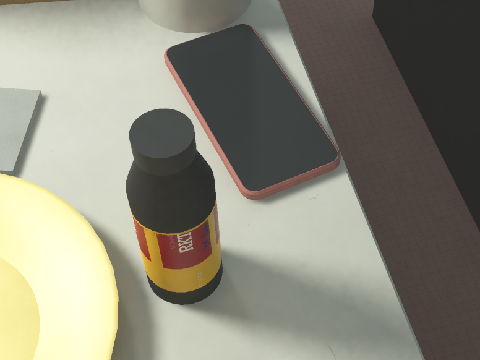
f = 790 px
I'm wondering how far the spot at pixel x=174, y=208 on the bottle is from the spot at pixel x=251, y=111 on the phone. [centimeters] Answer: ~16.6 cm
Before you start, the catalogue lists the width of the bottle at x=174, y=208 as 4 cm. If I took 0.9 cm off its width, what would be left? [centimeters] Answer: 3.1 cm
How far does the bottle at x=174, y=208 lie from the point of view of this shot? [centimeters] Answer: ~35.3 cm
